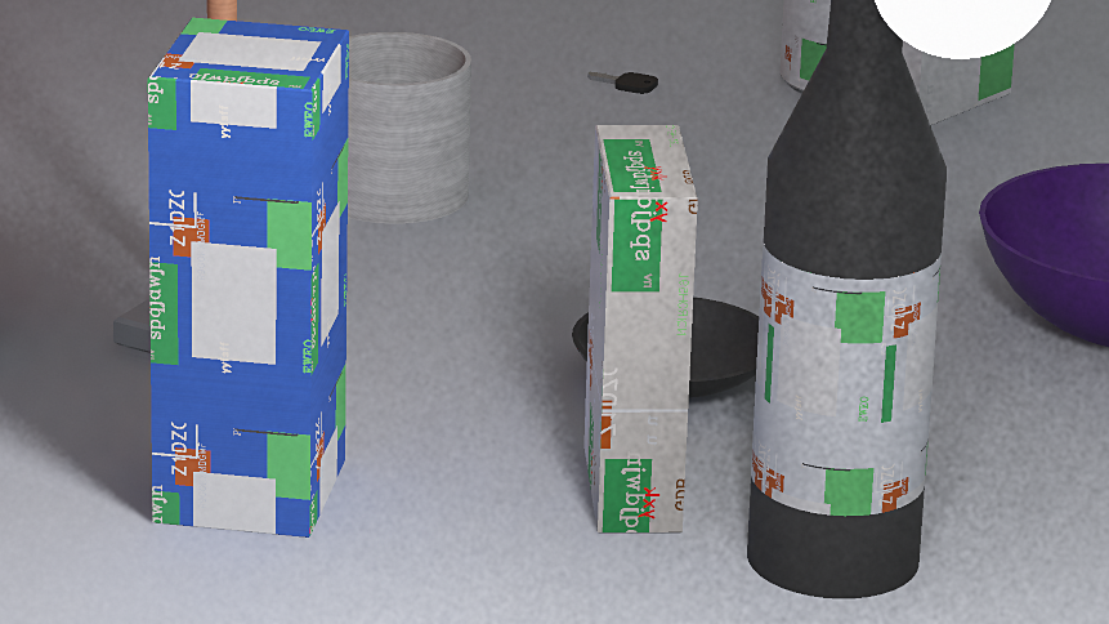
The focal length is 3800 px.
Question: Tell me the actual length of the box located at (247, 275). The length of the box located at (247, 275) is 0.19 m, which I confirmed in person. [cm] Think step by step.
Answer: Physical span ≈ 19.0 cm, as given
There's nothing to calculate: the length is 19.0 cm.
